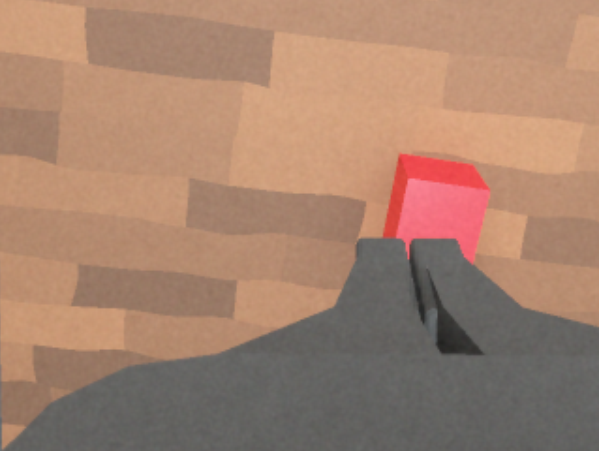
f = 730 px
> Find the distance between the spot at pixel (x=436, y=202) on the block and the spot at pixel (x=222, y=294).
~0.125 meters.
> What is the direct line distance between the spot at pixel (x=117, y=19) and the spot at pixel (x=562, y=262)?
~0.246 meters.
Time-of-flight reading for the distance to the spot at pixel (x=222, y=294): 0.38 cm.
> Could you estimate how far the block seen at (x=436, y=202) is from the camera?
~0.314 meters.
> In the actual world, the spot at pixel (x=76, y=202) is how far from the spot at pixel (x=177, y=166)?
~0.053 meters.
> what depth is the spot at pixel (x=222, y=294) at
That 0.38 cm doesn't fit this picture. I'd estimate 0.377 meters.
